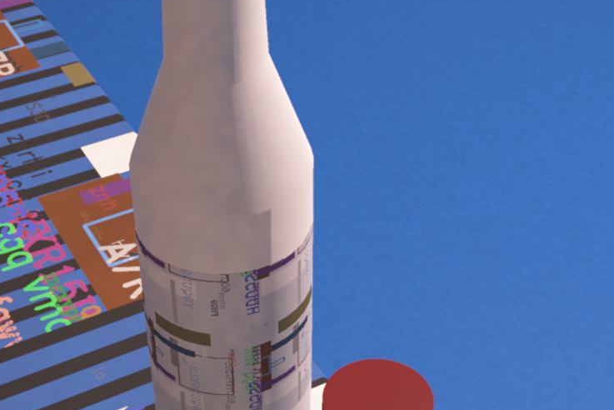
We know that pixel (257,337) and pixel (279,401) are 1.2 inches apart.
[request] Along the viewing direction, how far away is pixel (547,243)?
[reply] Depth: 56.4 inches.
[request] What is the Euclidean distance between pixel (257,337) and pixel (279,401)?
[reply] The answer is 1.2 inches.
